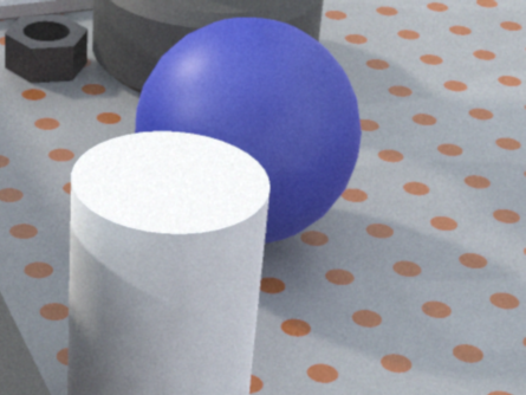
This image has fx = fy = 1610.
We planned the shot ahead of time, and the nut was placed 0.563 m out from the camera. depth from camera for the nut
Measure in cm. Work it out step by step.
Depth ~ 56.3 cm (from the question)
There's nothing to calculate: the depth is 56.3 cm.
